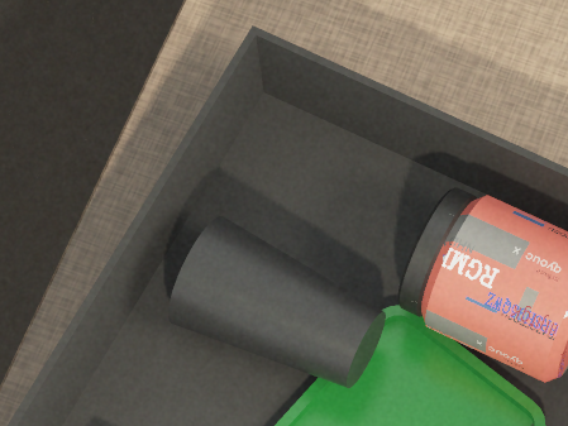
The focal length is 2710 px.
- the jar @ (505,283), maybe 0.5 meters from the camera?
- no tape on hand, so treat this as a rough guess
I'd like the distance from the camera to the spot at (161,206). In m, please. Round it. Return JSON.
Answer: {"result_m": 1.5}
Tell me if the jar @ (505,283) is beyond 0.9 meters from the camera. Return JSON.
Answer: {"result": true}
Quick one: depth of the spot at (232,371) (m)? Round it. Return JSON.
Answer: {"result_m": 1.5}
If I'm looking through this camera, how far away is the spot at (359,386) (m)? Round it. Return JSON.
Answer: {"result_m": 1.5}
